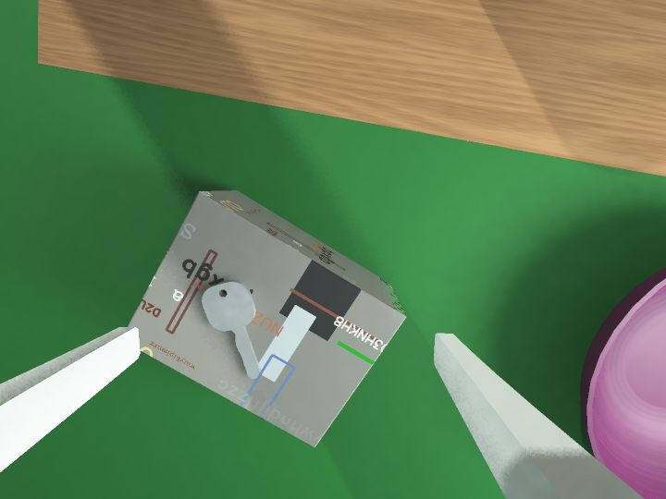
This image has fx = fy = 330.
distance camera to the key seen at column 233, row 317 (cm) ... 16.7
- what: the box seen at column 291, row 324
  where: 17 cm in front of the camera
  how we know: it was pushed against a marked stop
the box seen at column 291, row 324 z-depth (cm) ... 17
